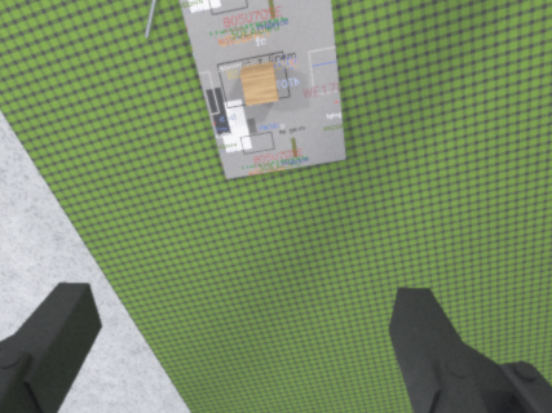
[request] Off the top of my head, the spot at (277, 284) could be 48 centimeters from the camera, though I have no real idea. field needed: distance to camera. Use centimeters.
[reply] approximately 54.5 centimeters
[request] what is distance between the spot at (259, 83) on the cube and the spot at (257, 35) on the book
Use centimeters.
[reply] approximately 4.9 centimeters
